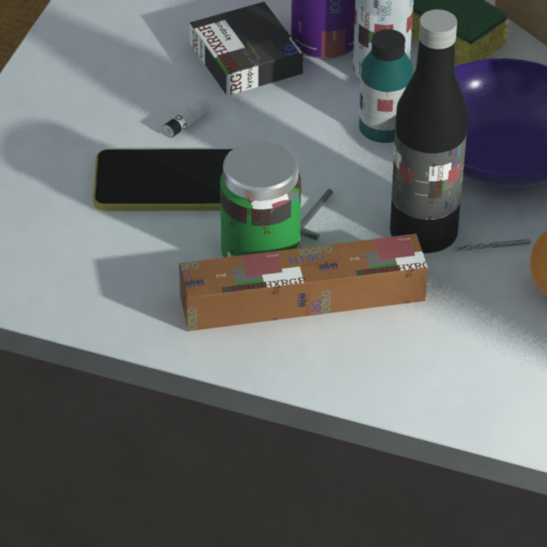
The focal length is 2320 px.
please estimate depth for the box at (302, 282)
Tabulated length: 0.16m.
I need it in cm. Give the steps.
Actual size ≈ 16.0 cm (your figure)
Edge pixels: (181, 297), (427, 266)
Apparent size = √((427 − 181)² + (297 − 266)²) = 248 px
Depth = focal length × actual size ÷ apparent size = 2320 × 16.0 ÷ 248 = 149.7 cm
